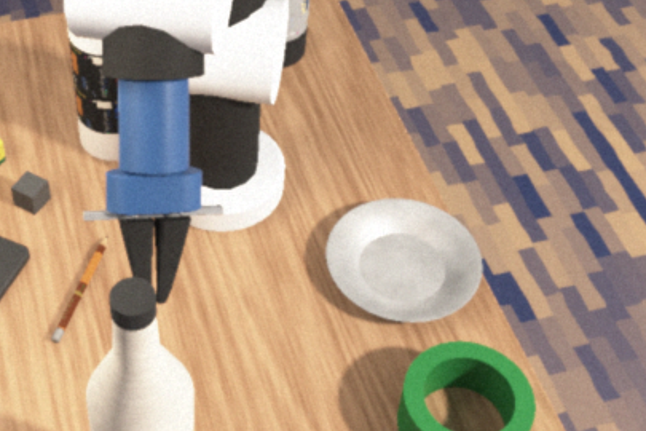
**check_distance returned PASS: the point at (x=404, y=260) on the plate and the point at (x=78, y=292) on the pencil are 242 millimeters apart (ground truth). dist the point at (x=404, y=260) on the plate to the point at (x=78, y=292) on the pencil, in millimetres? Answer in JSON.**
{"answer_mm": 242}

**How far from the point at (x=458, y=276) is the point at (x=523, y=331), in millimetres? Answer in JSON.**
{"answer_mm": 577}

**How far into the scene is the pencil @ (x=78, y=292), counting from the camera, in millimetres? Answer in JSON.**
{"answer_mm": 842}

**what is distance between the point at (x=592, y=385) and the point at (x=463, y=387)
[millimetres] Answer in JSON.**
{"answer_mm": 606}

